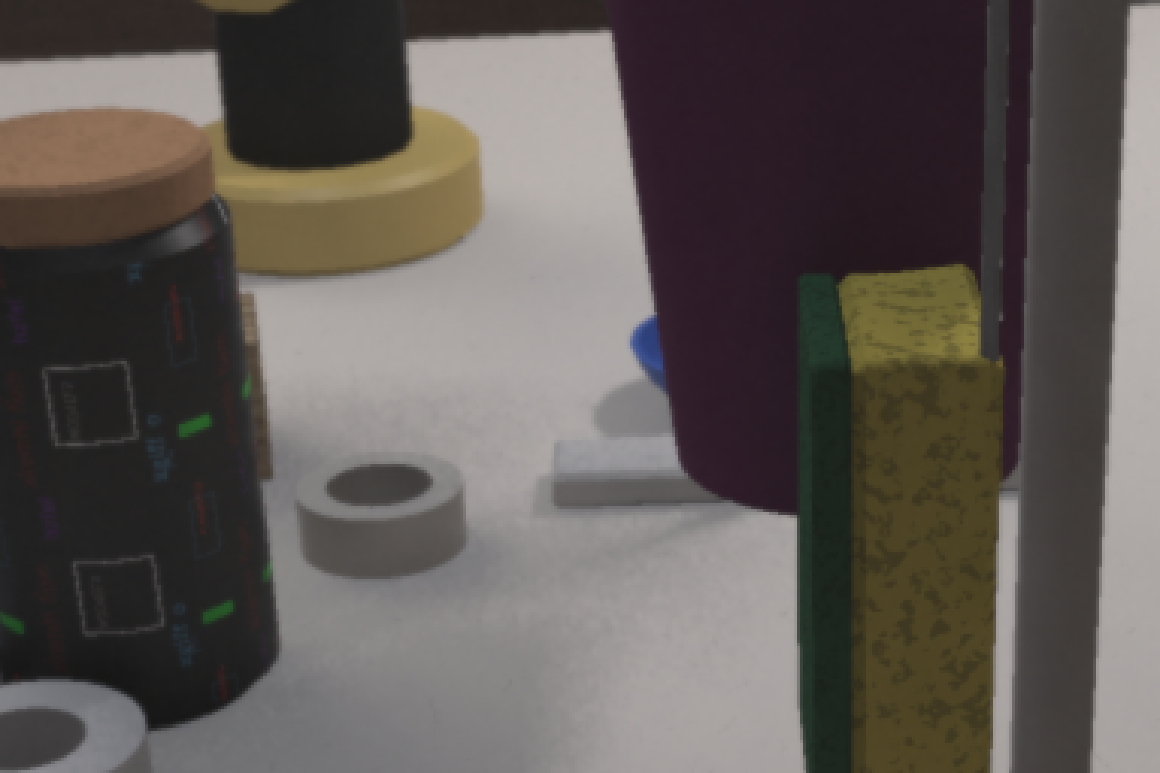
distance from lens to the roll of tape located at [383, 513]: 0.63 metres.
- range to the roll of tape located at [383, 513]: 0.63 metres
